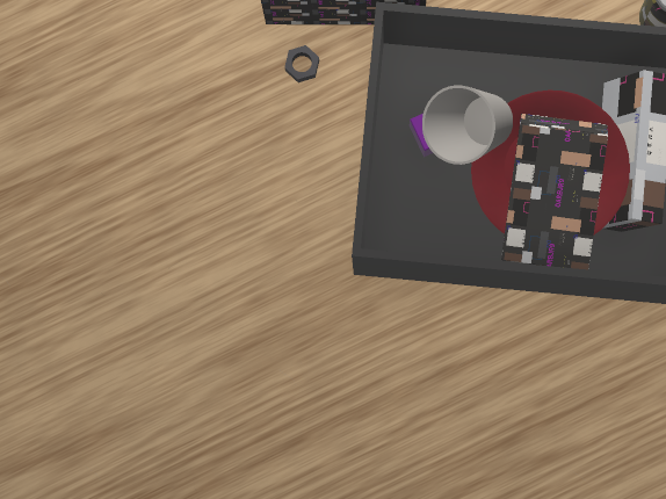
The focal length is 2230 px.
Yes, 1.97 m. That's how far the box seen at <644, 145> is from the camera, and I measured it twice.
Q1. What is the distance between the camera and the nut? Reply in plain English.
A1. It's 2.06 m away.

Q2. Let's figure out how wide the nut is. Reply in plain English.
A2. 0.03 m

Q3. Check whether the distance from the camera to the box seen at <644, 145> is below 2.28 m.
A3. yes

